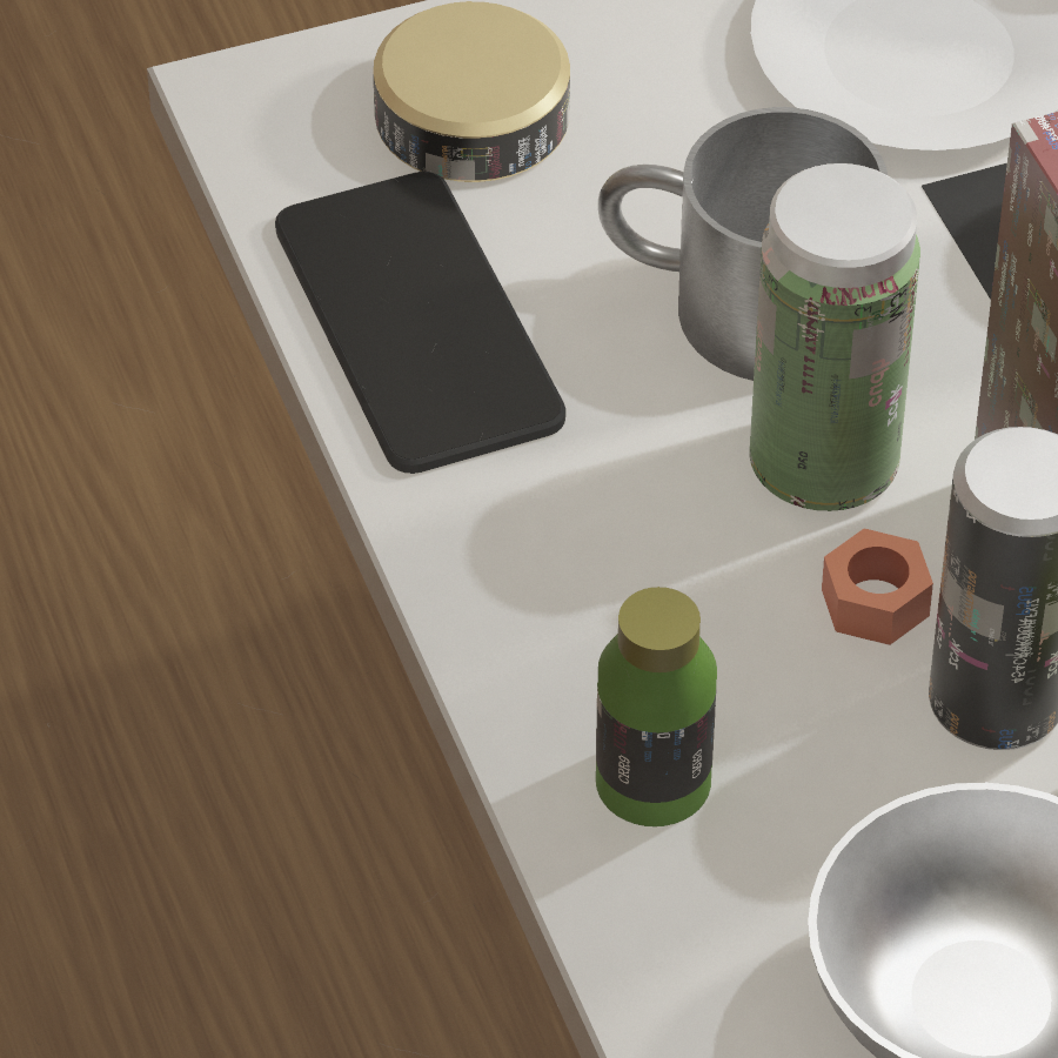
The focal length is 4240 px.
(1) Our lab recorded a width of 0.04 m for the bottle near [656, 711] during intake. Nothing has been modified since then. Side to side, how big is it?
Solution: 0.04 m
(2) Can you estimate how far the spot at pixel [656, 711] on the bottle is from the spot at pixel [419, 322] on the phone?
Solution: about 0.26 m
